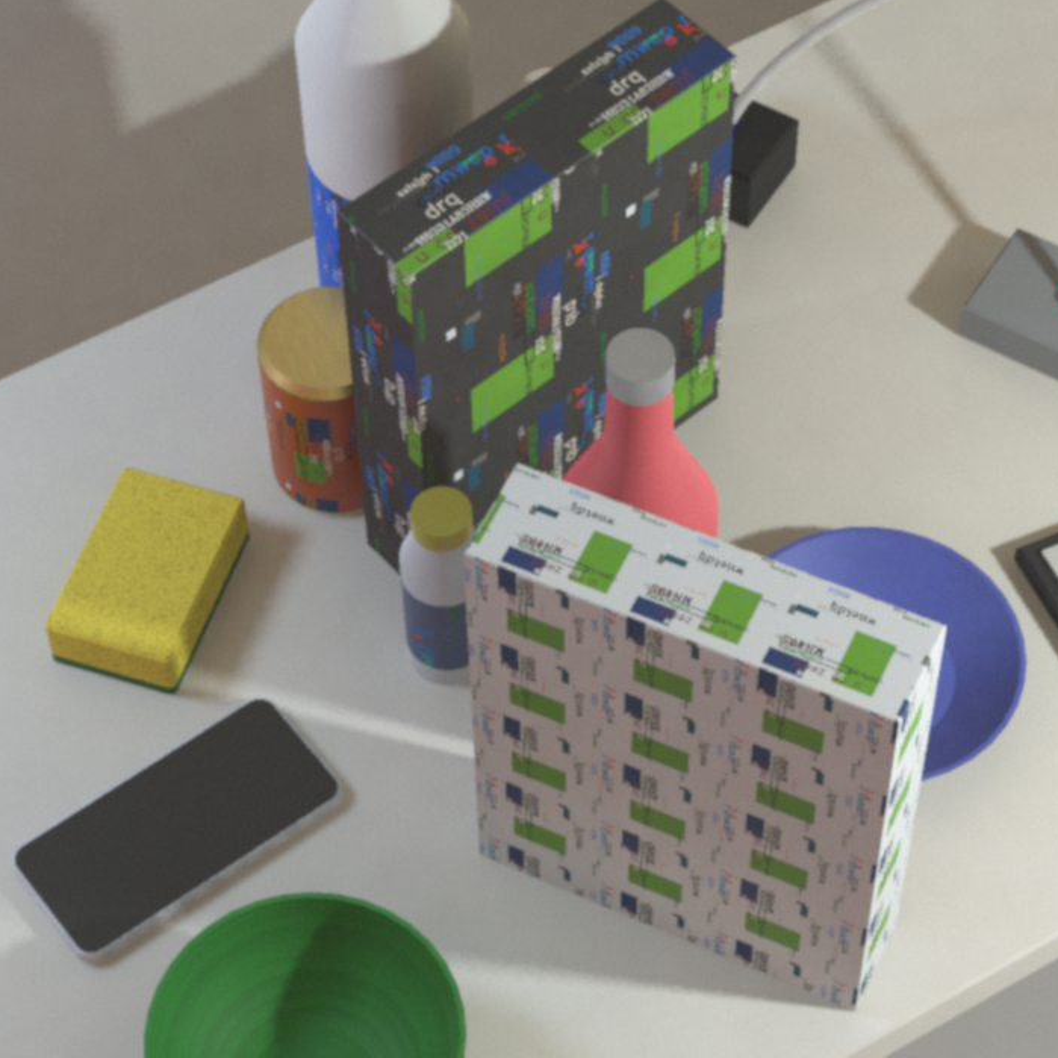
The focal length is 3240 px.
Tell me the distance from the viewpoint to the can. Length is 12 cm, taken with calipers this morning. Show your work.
Real size ≈ 12.0 cm (from the question)
Edge pixels: (297, 293), (318, 510)
Size in the image = √((318 - 297)² + (510 - 293)²) = 218 px
Distance = focal length · real size / size in the image = 3240 · 12.0 / 218 = 178.3 cm
